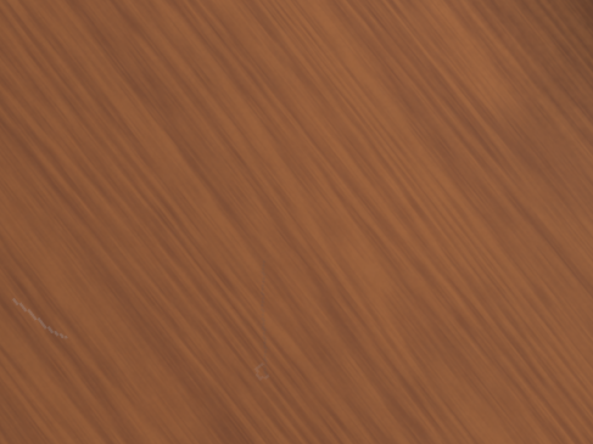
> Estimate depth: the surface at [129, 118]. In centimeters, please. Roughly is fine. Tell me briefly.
The distance between the lens and the surface at [129, 118] is 36 cm.
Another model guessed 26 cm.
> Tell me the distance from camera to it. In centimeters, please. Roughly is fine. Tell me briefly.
Seen from the camera, the surface at [129, 118] lies at a depth of 36 cm.
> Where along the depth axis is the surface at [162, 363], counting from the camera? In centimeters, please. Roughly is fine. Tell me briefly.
Relative to the camera, the surface at [162, 363] sits at a depth of 36 cm.
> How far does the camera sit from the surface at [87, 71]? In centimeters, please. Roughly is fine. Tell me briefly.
In camera coordinates, the surface at [87, 71] has a depth of 36 cm.
